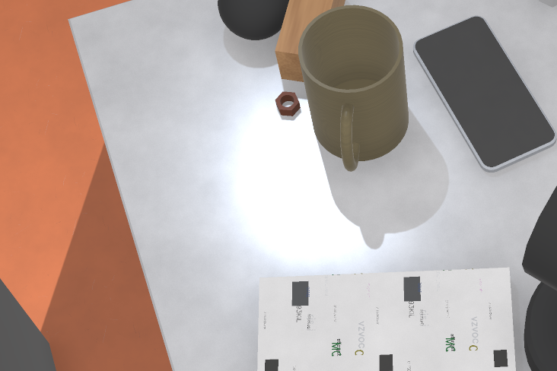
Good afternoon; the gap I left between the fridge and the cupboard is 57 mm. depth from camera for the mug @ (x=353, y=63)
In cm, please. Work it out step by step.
True size: about 13.7 cm
Endpoints: (341, 6), (372, 158)
Size in the image = sqrt((372 - 341)^2 + (158 - 6)^2) = 155 px
Focal length: about 1350 px
Depth = focal length * true size / size in the image = 1350 * 13.7 / 155 = 119.3 cm
